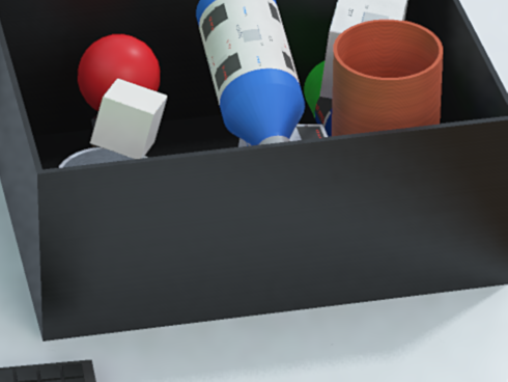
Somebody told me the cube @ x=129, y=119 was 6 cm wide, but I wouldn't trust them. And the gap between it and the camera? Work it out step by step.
Physical span ~ 5.0 cm
Endpoints: (99, 109), (156, 129)
Span in the image = sqrt((156 - 99)**2 + (129 - 109)**2) = 60 px
Focal length ~ 3090 px
Depth = focal length * physical span / span in the image = 3090 * 5.0 / 60 = 257.5 cm
